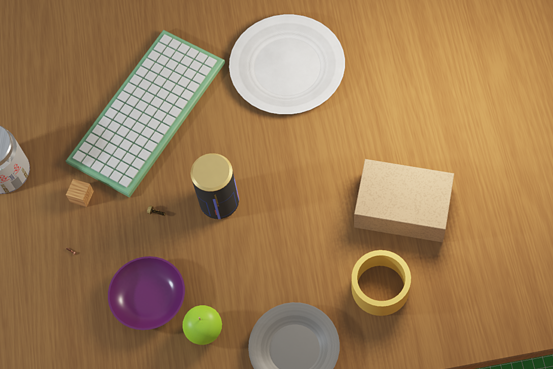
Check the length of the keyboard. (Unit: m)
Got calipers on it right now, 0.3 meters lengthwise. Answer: 0.3 meters
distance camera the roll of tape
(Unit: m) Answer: Approx. 1.71 meters
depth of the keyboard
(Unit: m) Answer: Approx. 1.85 meters
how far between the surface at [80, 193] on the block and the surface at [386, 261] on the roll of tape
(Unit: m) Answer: Approx. 0.52 meters
